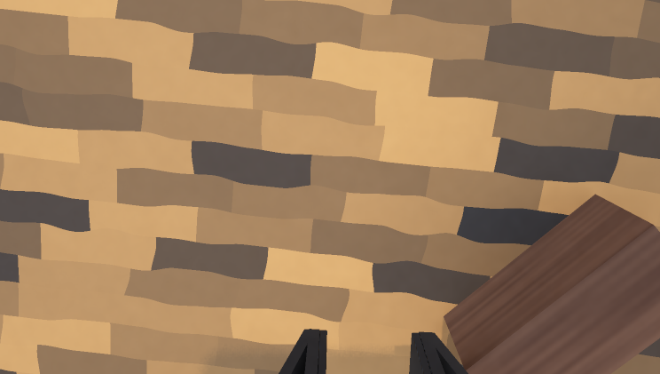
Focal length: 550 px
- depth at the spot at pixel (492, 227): 6 inches
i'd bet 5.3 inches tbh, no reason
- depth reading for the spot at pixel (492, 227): 6 inches
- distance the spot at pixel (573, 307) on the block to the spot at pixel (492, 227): 1.3 inches
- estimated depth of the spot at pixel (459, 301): 6.2 inches
